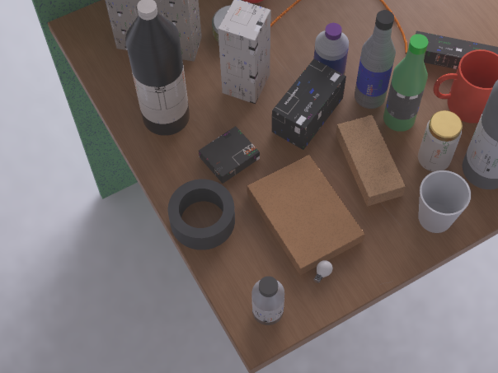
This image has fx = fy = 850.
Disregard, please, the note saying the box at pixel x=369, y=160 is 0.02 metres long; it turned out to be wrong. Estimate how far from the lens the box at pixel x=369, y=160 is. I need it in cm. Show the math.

Physical span ≈ 16.2 cm
Endpoints: (353, 120), (387, 199)
Span in pixels = √((387 − 353)² + (199 − 120)²) = 86 px
Distance from the camera = focal length × physical span ÷ span in pixels = 850 × 16.2 ÷ 86 = 160.1 cm
